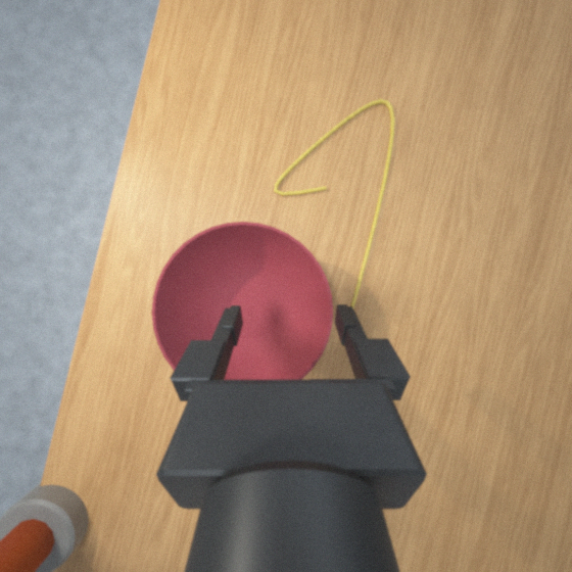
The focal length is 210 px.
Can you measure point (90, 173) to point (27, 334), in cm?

approximately 74.6 cm

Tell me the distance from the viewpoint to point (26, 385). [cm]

approximately 89 cm

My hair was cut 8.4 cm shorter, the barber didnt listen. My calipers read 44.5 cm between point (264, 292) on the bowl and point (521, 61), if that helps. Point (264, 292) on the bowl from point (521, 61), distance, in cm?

44.5 cm

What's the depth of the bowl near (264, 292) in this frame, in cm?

approximately 25.6 cm

